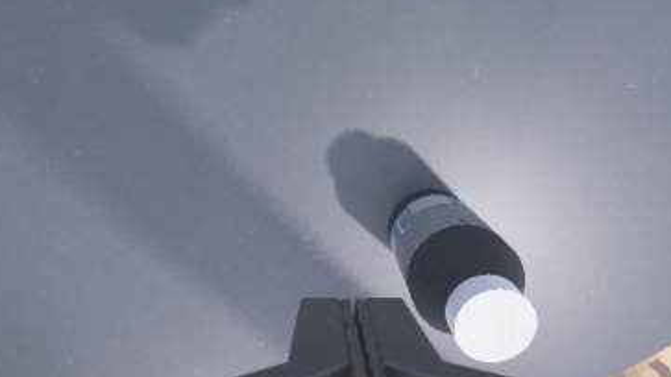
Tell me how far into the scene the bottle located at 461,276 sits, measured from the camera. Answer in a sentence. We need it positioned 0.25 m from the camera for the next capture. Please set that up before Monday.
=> It's roughly 0.19 m from the lens.
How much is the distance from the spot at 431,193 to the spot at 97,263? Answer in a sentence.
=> It's about 0.205 m.
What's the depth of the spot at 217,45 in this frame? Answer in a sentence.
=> It's about 0.259 m away.
